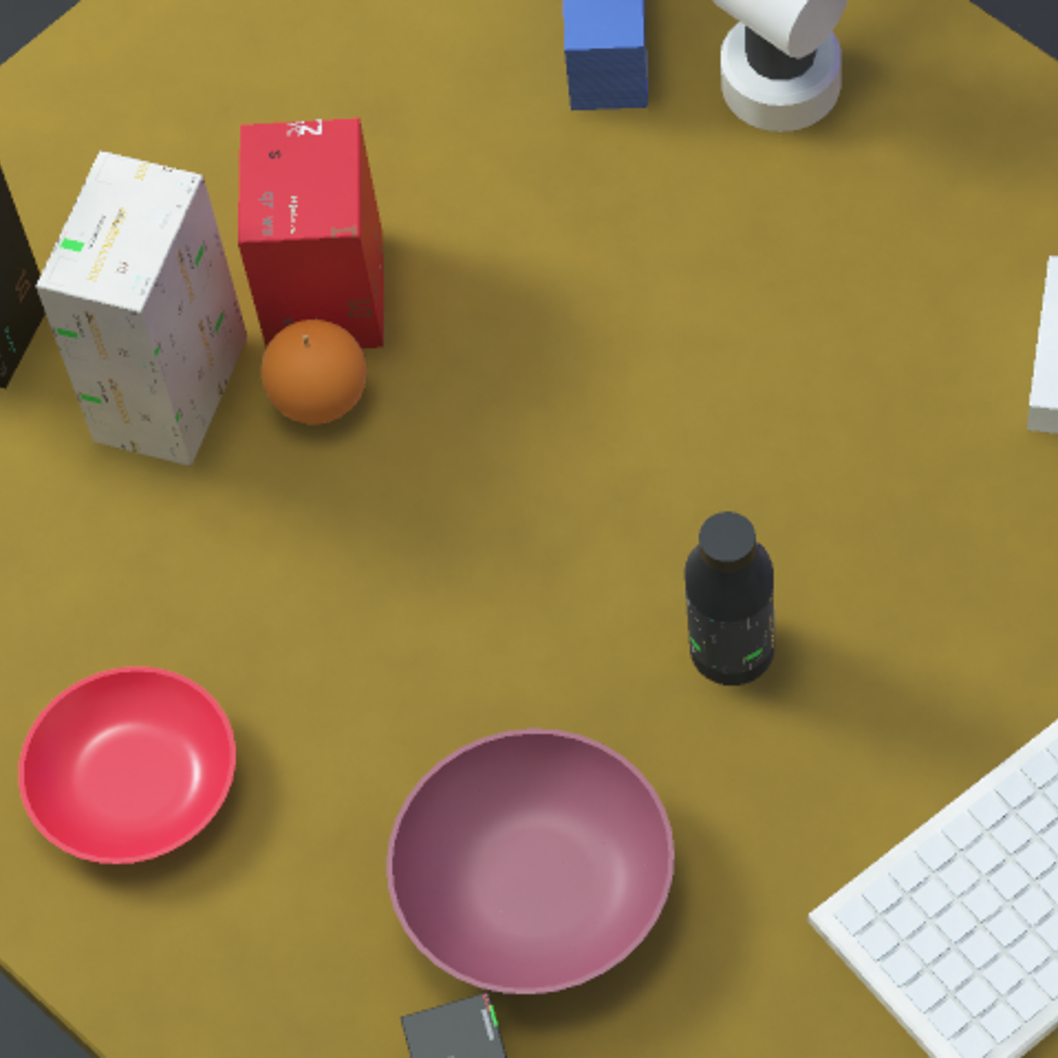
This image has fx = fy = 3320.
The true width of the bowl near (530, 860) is 15 cm.
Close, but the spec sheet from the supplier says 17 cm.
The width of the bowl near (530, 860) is 17 cm.
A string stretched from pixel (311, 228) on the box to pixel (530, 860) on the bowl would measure 42 cm.
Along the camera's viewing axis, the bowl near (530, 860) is 200 cm out.
